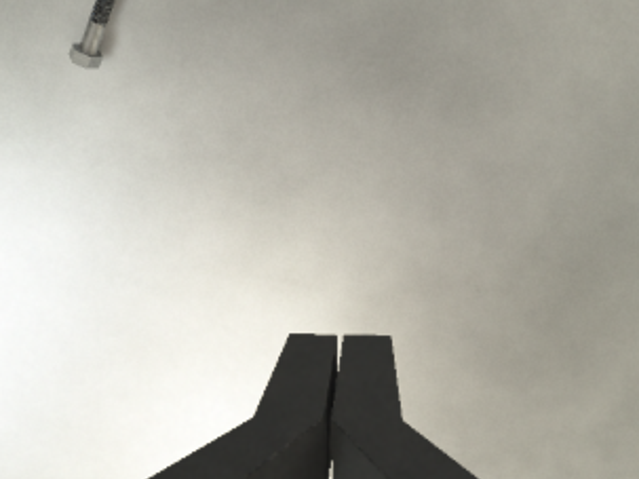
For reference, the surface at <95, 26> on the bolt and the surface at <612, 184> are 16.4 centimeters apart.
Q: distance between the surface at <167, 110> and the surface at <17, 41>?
4.7 centimeters.
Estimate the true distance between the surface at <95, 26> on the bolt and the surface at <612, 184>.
16.4 centimeters.
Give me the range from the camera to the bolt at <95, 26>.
23.3 centimeters.
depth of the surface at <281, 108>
24.7 centimeters.
